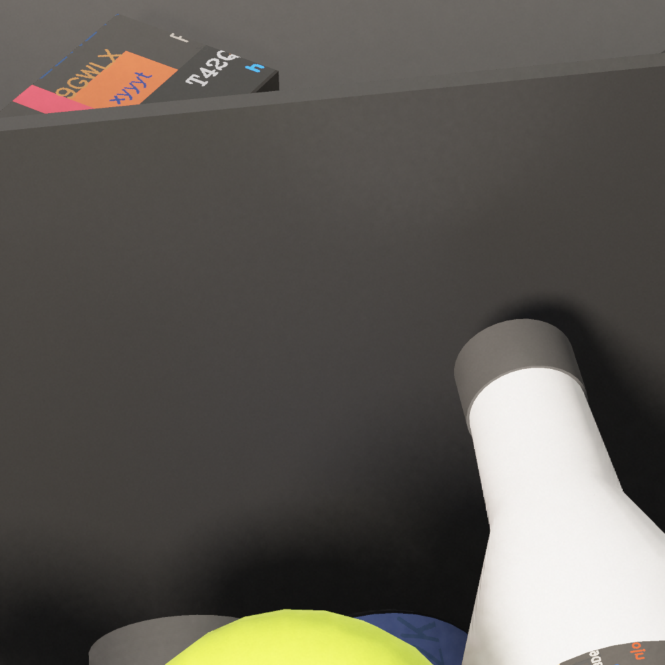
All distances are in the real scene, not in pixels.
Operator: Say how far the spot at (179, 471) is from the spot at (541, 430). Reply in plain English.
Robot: About 12.3 cm apart.
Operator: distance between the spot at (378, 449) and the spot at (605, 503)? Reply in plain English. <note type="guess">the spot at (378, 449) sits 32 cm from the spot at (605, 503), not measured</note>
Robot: That's roughly 12.3 cm.
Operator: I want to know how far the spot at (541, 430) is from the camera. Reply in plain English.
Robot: Close to 50.5 cm.
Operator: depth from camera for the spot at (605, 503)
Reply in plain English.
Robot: 48 cm, roughly.
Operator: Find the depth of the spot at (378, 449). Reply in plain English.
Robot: I'd say 59.3 cm.
